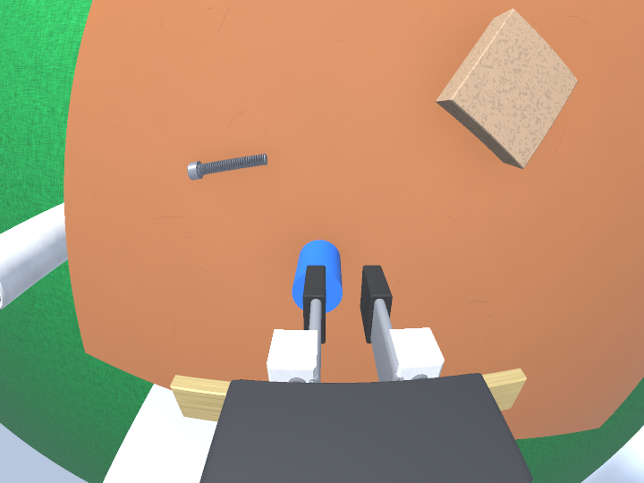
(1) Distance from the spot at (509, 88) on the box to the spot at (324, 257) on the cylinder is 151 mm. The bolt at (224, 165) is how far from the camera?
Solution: roughly 183 mm
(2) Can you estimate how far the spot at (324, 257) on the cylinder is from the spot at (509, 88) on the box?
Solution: 151 mm
